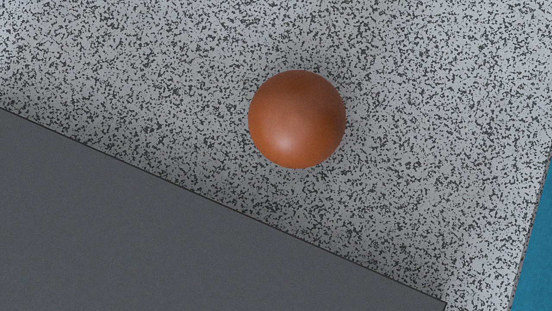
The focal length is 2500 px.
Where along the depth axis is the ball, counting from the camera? 1129 millimeters
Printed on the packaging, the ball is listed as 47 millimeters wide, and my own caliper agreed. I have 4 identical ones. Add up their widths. 188 millimeters
